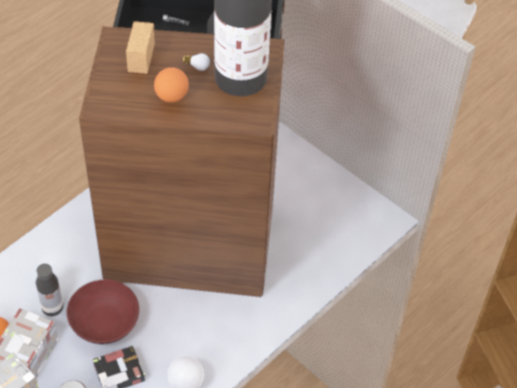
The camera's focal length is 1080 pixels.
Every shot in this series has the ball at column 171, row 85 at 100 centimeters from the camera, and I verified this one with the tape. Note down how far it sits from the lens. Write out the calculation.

Distance from the camera ≈ 100.0 cm (from the question)
There's nothing to calculate: the depth is 100.0 cm.
